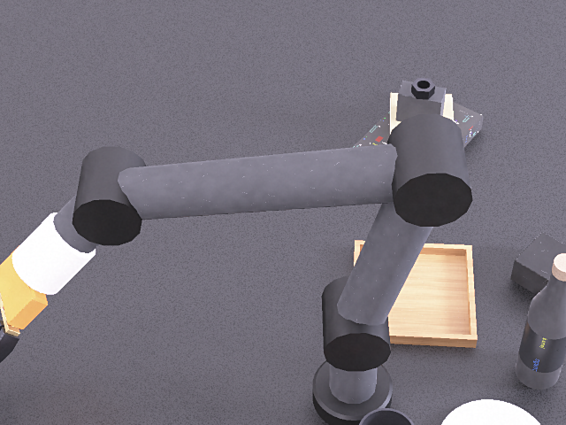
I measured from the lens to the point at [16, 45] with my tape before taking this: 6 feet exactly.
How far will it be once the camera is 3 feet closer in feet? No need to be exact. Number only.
3
